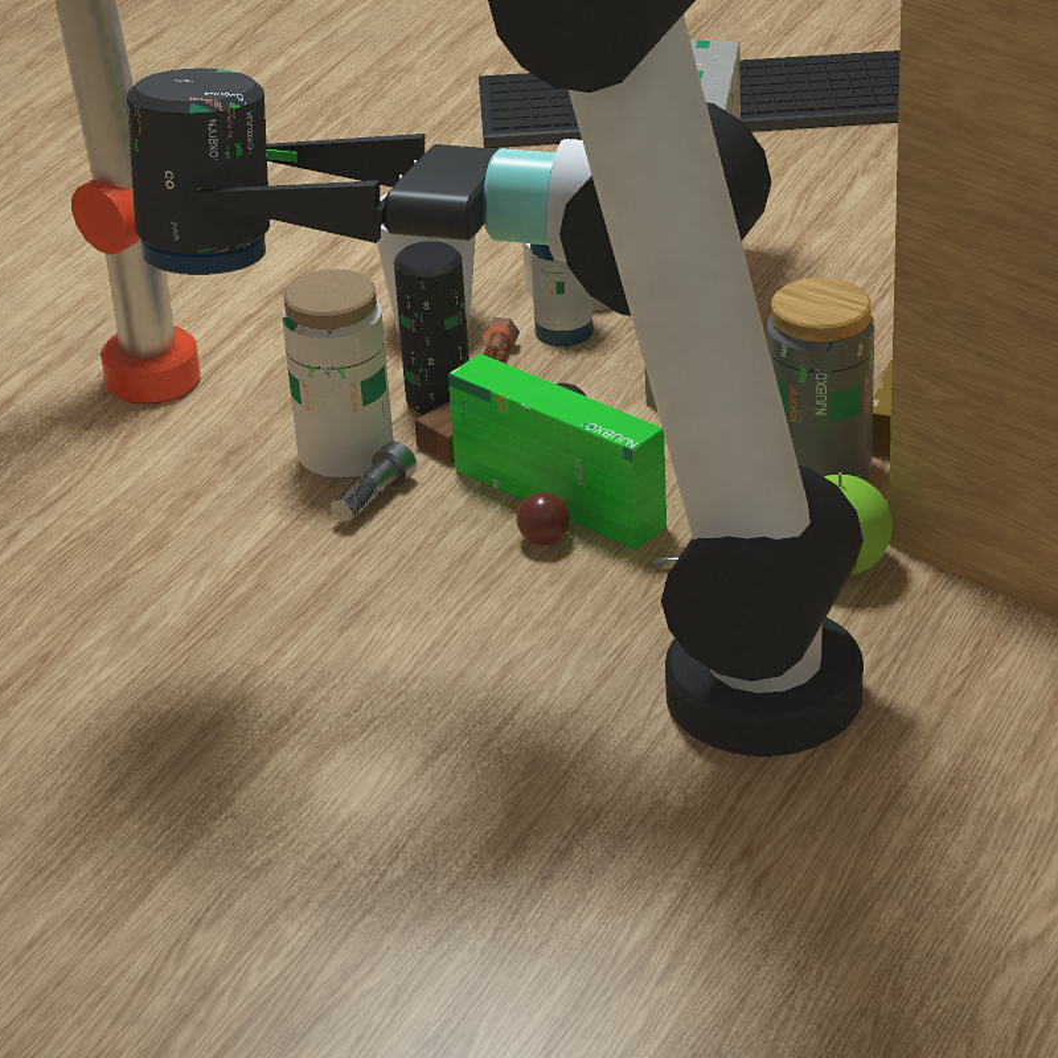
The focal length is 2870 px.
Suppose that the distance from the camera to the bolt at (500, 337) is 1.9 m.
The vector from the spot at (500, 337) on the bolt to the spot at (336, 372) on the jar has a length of 0.2 m.
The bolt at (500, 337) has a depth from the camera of 1.9 m.
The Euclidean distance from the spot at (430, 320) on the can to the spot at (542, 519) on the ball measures 0.2 m.
